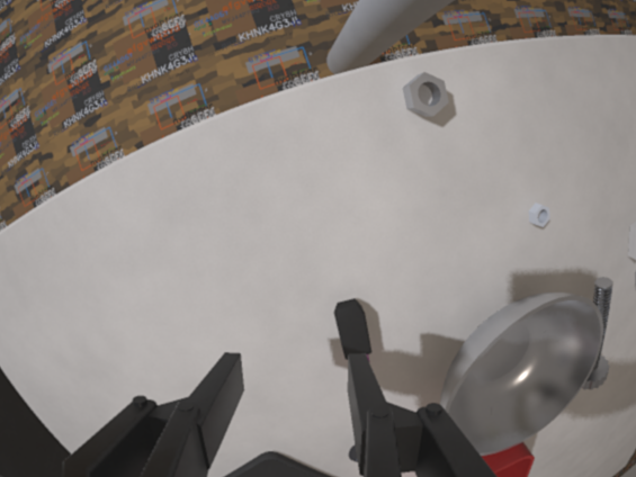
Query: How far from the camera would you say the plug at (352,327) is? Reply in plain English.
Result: The camera is separated from the plug at (352,327) by 17.7 cm.
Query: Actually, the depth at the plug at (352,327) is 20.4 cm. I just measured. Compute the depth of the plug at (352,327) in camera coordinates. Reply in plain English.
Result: The depth of the plug at (352,327) is 20.4 cm.
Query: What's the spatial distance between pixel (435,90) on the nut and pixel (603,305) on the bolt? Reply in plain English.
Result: Taking depth into account, pixel (435,90) on the nut and pixel (603,305) on the bolt are 23.2 cm apart.
